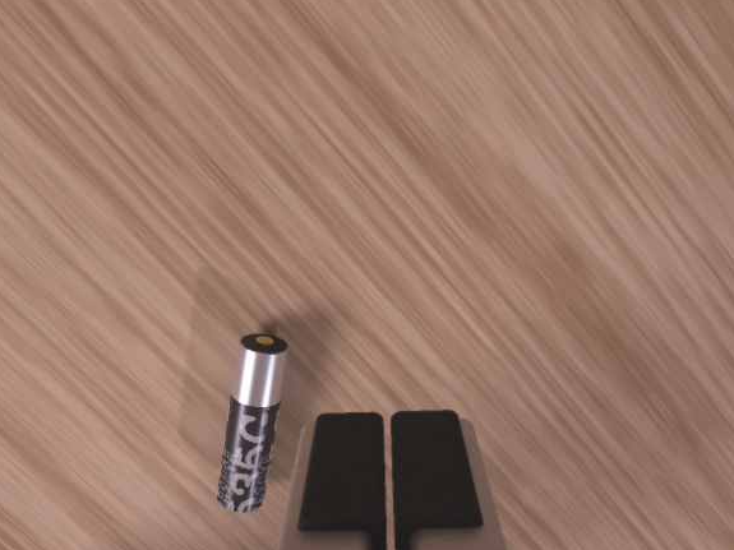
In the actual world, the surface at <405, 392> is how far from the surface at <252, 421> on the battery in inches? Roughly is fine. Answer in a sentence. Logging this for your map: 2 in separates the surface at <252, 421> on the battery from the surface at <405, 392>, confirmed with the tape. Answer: Going straight from the surface at <252, 421> on the battery to the surface at <405, 392> covers 2 in.
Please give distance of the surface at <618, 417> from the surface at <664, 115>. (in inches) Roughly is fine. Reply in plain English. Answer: Straight-line distance, the surface at <618, 417> to the surface at <664, 115>: 4 in.
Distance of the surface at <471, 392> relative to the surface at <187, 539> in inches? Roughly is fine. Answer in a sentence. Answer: The distance from the surface at <187, 539> to the surface at <471, 392> is 4 in.
